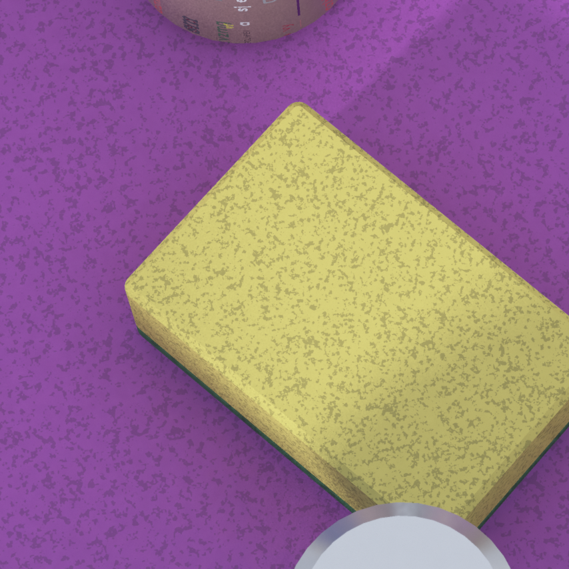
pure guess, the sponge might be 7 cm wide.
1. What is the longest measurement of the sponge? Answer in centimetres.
Around 11.3 cm, longest side.
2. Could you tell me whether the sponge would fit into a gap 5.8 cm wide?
Nope.
